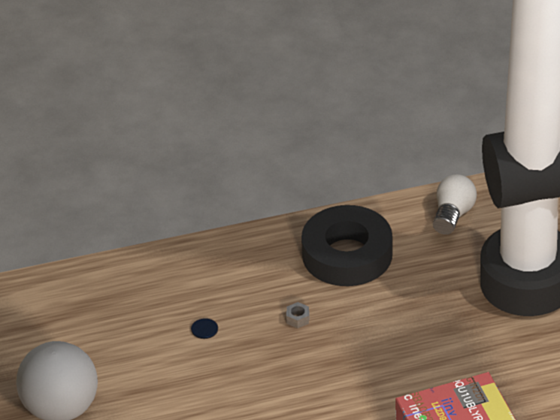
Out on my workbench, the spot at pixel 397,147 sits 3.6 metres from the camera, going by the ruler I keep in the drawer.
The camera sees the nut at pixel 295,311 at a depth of 2.53 metres.
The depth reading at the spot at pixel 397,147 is 3.6 metres.
